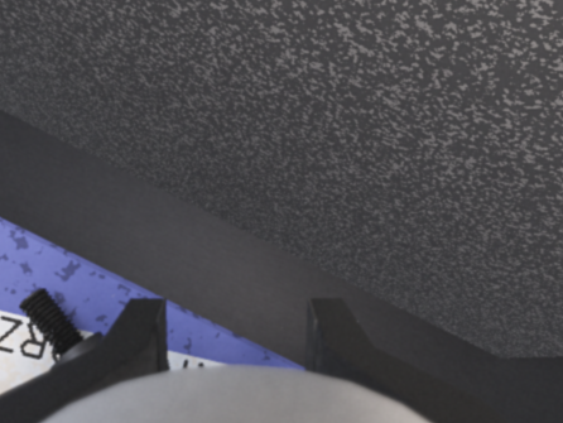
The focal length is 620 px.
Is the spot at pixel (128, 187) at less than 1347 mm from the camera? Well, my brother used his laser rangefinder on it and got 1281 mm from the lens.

Yes.

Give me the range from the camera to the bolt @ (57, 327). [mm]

239

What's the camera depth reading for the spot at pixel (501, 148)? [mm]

580

